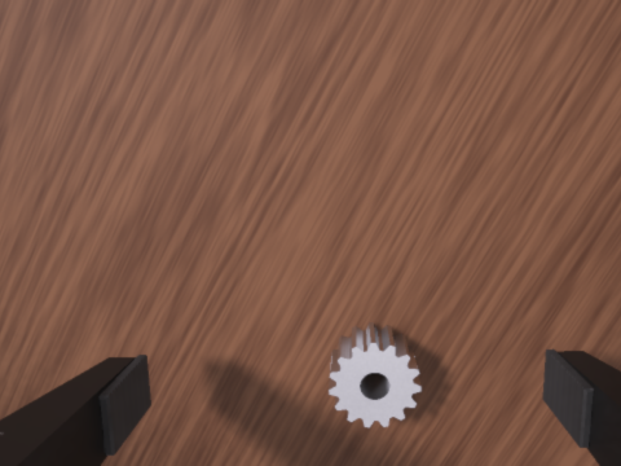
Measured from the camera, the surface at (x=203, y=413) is 149 mm away.
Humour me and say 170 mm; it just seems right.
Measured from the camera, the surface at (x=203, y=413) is 149 mm away.
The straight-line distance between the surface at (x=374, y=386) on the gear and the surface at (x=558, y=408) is 47 mm.
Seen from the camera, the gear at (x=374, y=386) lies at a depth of 136 mm.
